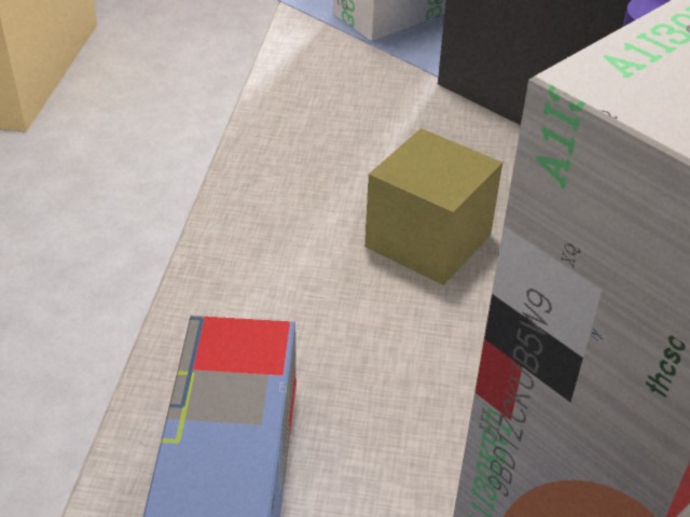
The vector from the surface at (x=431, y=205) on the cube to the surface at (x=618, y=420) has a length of 22cm.
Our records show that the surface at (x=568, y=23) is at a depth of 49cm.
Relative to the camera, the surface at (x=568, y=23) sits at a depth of 49cm.
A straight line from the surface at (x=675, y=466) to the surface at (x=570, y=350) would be 3cm long.
